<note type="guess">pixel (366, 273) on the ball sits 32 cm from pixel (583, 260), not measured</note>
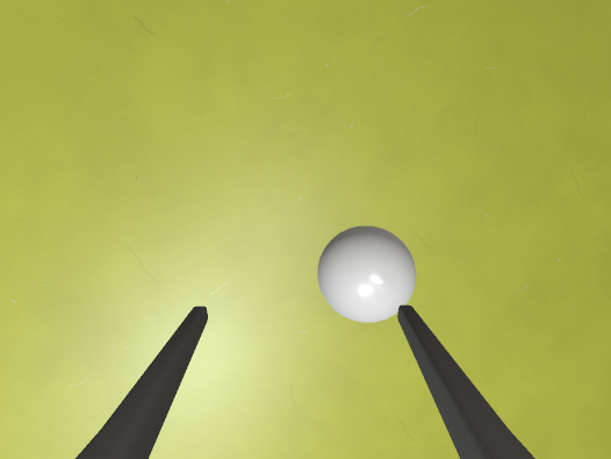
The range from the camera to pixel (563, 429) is 27.5 cm.
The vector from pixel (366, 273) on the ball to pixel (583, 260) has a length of 23.9 cm.
